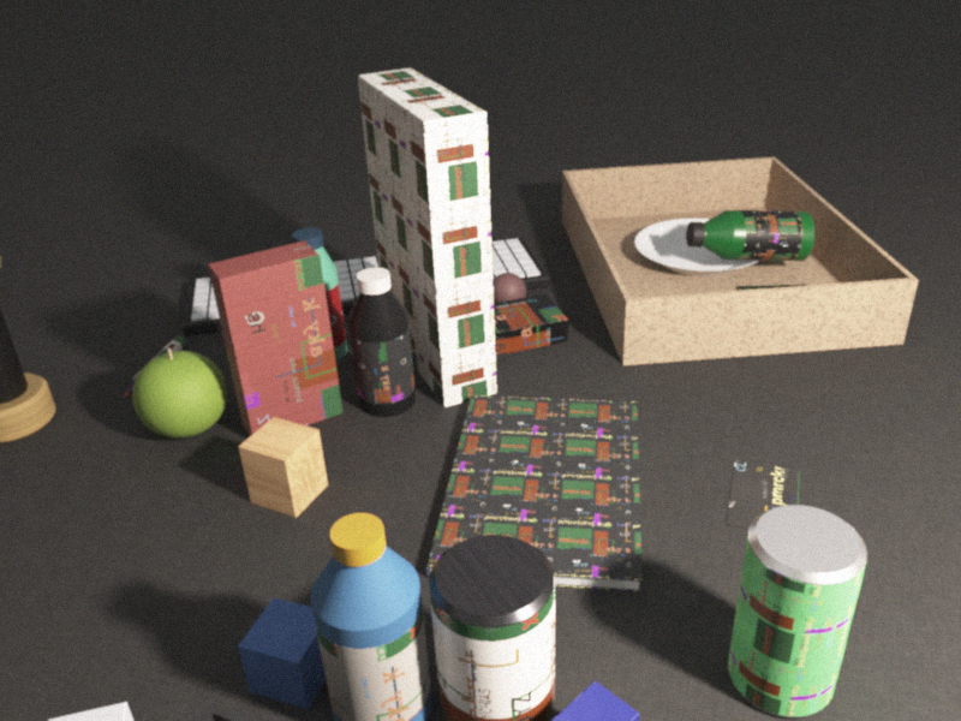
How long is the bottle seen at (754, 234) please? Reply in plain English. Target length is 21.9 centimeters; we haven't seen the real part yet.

The true length of the bottle seen at (754, 234), not its pixel size, is 14.7 centimeters.

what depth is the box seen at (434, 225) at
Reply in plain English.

The camera sees the box seen at (434, 225) at a depth of 76.6 centimeters.

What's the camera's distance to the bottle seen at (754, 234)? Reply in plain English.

Seen from the camera, the bottle seen at (754, 234) lies at a depth of 102 centimeters.

